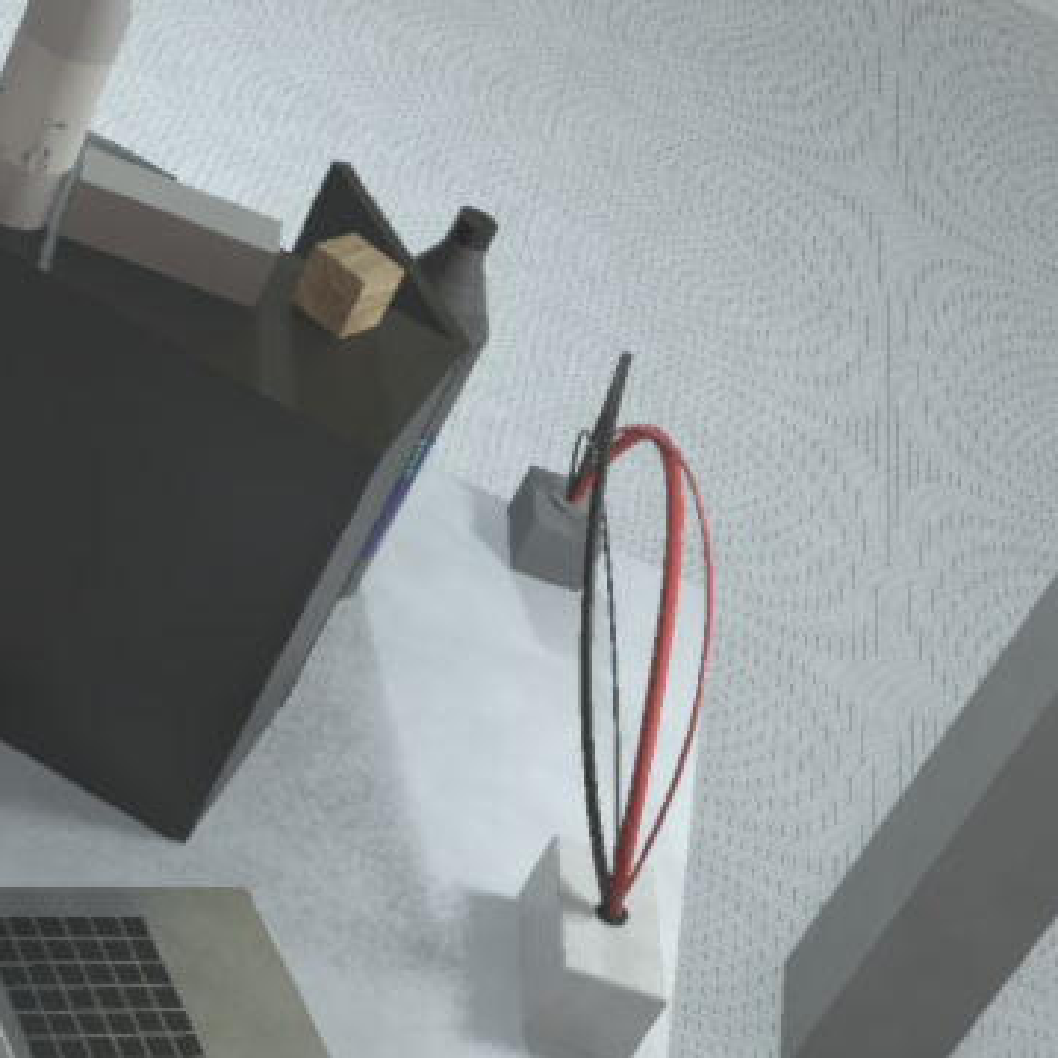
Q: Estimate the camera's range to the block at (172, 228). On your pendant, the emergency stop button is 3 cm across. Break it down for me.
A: Physical size: about 12.7 cm
Endpoints: (73, 190), (271, 266)
Size in pixels = sqrt((271 - 73)^2 + (266 - 190)^2) = 212 px
Focal length: about 2890 px
Distance = focal length * physical size / size in pixels = 2890 * 12.7 / 212 = 173.1 cm
